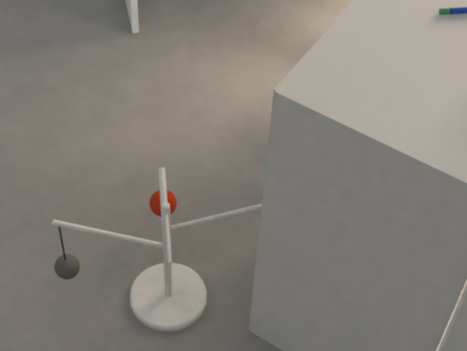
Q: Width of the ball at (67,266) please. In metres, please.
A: 0.04 metres.
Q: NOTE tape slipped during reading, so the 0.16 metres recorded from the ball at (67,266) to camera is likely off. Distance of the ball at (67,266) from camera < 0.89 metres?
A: No.
